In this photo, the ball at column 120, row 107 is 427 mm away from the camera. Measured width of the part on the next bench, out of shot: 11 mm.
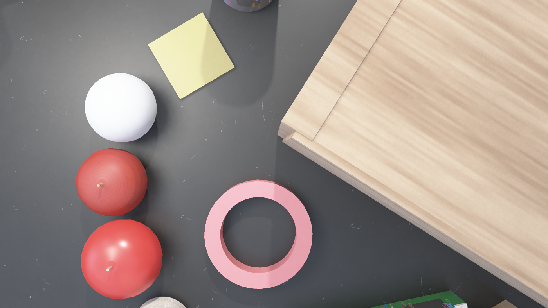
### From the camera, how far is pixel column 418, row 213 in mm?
205

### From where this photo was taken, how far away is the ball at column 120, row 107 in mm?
427

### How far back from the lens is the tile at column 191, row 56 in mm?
483

